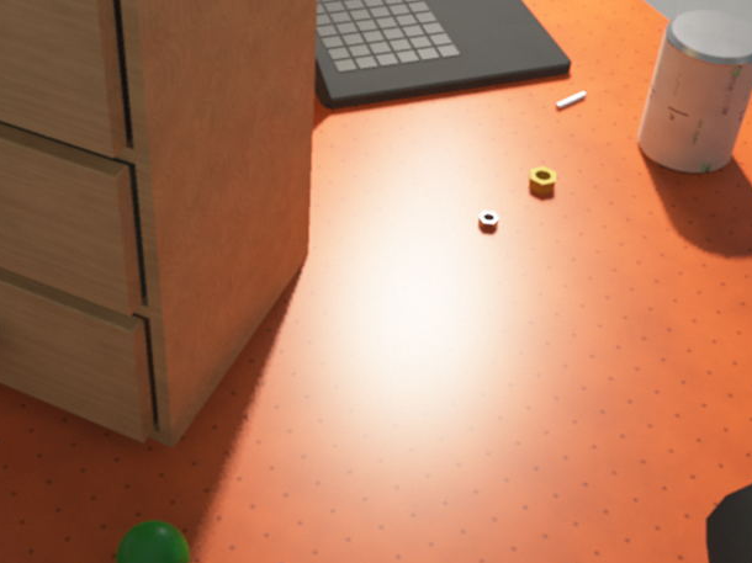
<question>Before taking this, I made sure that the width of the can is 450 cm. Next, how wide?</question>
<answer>450 cm can't be right. It looks like about 7 cm.</answer>
